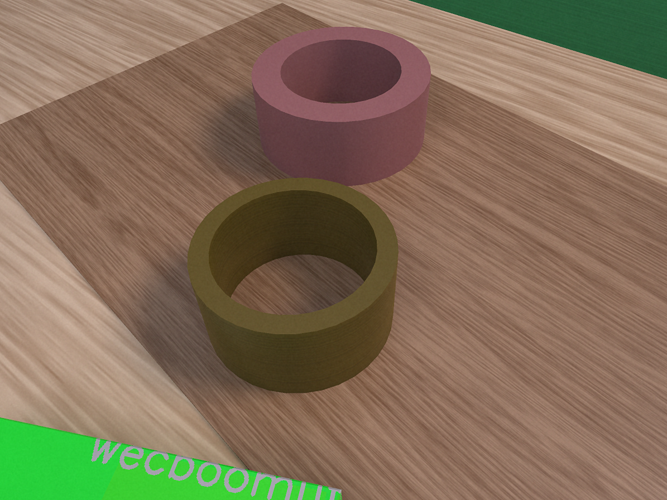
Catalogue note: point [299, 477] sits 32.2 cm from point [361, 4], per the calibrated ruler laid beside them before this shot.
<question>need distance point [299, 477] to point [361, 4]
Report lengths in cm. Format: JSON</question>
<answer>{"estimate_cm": 32.2}</answer>
